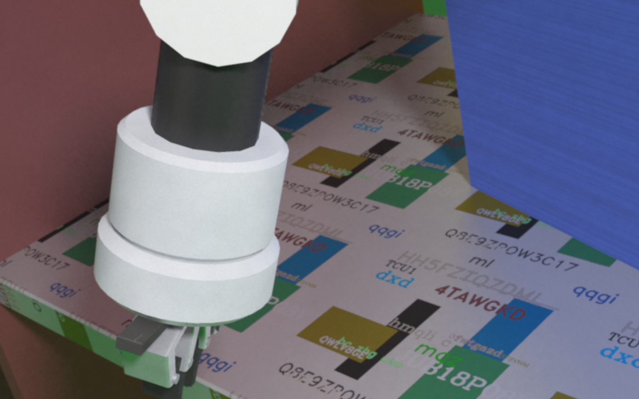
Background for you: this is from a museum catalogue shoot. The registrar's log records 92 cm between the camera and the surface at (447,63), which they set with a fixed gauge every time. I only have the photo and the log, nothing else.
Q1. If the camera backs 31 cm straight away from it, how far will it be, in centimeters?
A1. 123 cm.

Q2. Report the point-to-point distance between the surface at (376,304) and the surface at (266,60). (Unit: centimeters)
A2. 29 cm.

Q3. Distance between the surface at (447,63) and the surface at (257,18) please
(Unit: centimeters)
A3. 60 cm.

